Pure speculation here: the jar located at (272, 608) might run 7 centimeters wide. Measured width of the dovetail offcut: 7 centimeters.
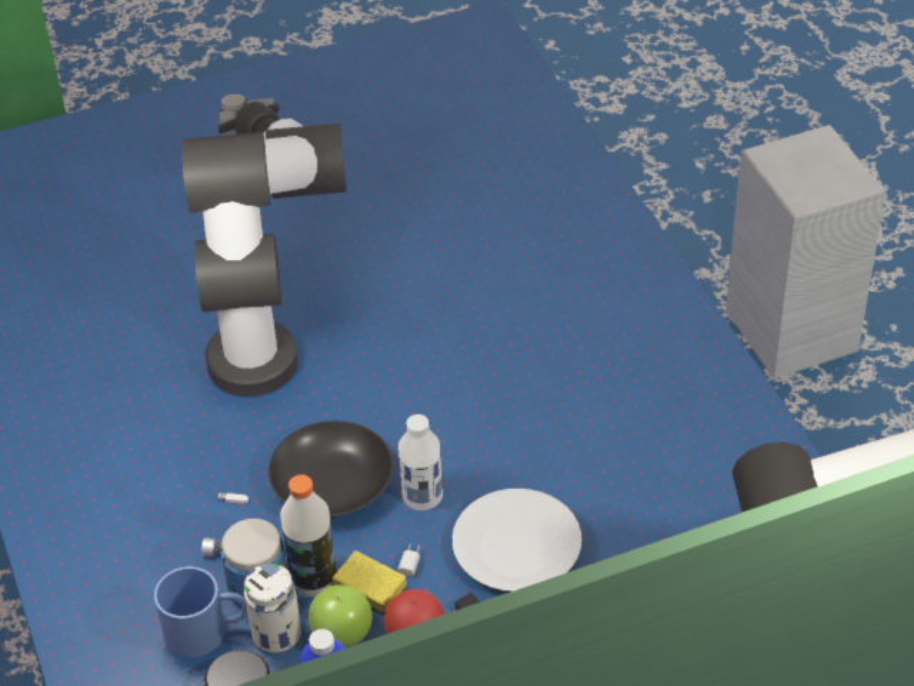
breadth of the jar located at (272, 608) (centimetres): 6
